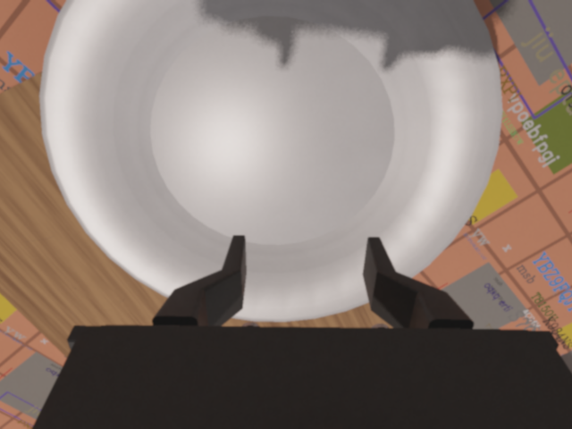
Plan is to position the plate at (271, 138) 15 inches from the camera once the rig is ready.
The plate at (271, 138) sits 10 inches from the camera.
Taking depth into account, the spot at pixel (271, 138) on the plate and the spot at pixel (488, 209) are 6 inches apart.
